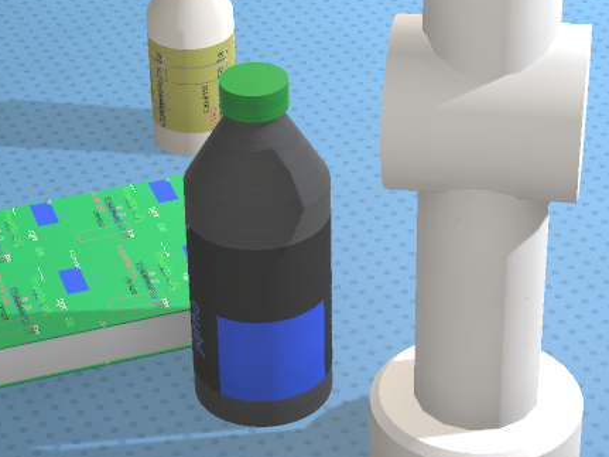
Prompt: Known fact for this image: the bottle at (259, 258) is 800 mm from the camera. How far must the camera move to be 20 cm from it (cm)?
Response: 60 cm

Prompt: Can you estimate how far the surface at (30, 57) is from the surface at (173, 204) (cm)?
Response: 20.1 cm

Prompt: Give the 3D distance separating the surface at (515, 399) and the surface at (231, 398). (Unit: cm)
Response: 12.1 cm

